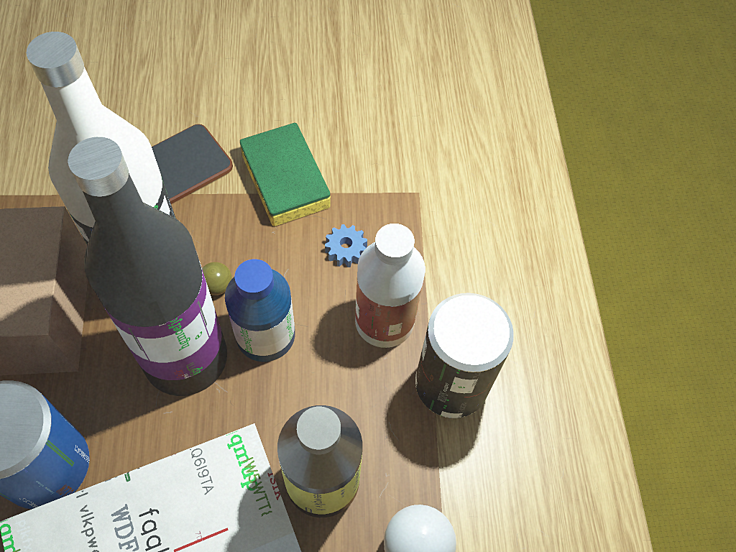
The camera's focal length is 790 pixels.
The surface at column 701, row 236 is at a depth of 168.8 cm.
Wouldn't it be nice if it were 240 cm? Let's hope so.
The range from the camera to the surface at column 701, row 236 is 168.8 cm.
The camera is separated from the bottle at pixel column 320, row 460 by 55 cm.
